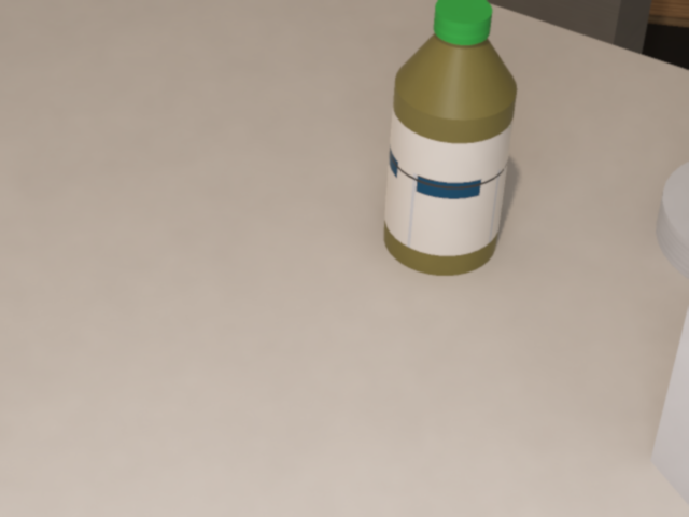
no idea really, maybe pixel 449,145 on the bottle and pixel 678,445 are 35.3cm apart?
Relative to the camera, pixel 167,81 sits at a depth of 103.2cm.
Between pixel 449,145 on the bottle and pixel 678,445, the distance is 19.8cm.
